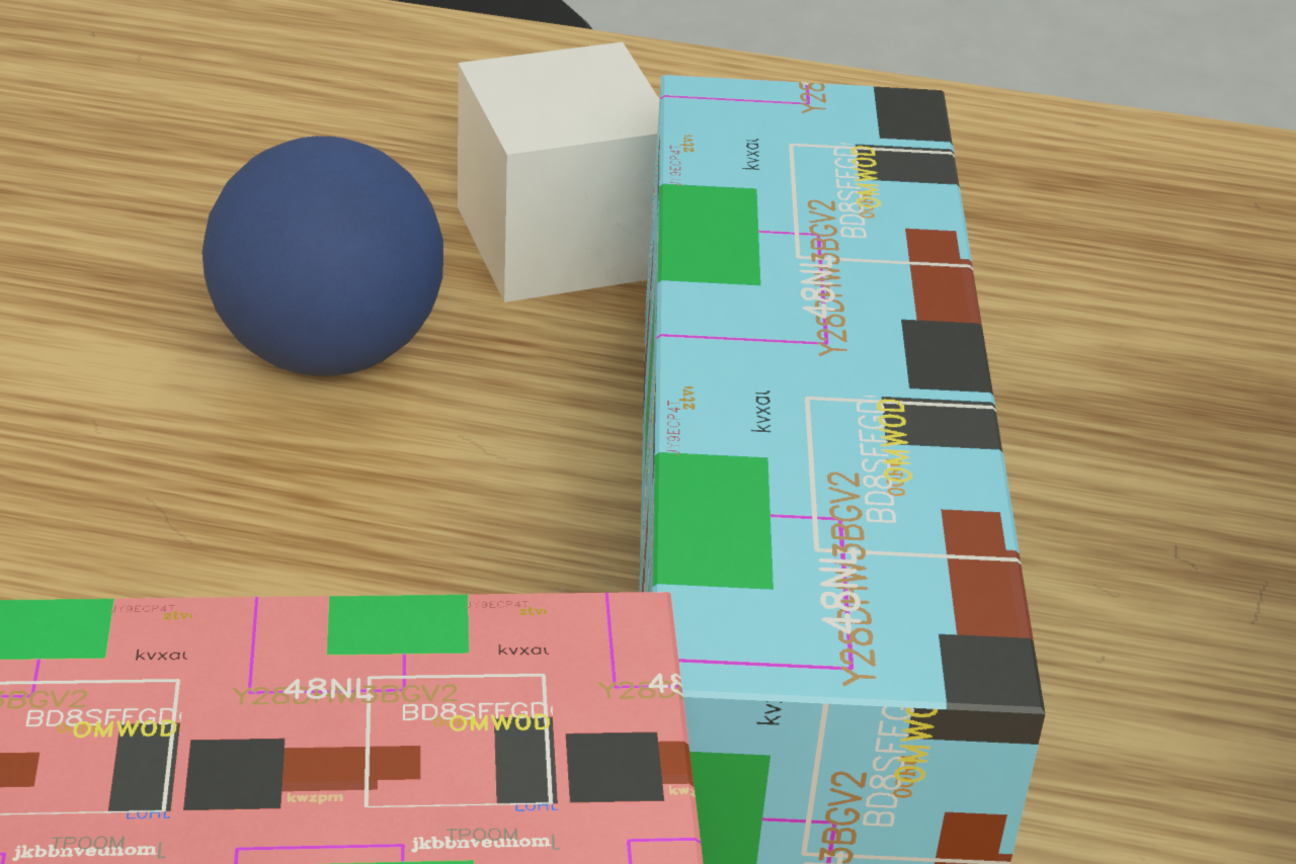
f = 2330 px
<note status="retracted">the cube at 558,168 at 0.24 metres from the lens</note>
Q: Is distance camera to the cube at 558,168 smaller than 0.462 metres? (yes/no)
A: No
